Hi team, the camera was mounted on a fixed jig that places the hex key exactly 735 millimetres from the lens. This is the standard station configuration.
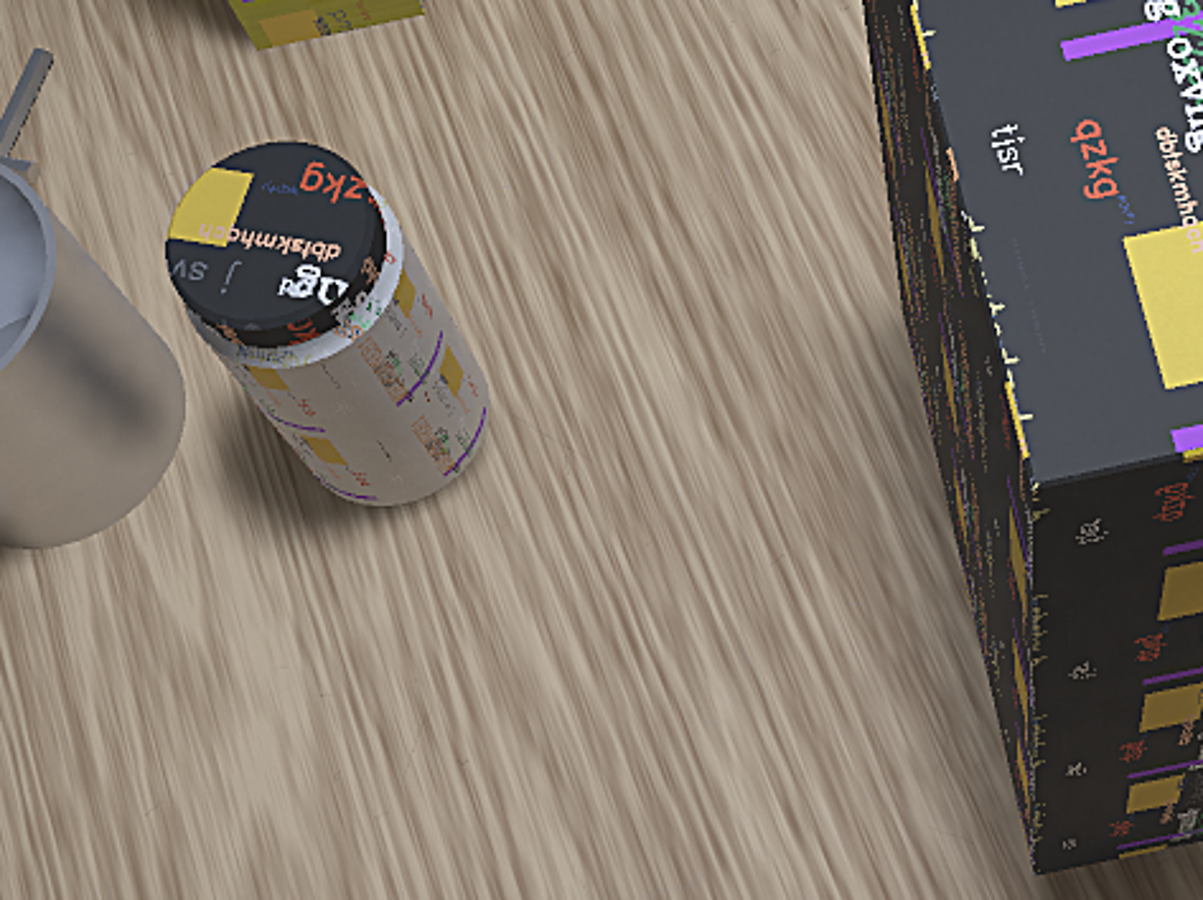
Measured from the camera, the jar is 559 millimetres away.
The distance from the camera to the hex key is 735 millimetres.
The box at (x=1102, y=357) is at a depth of 337 millimetres.
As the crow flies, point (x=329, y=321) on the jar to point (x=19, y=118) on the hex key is 250 millimetres.
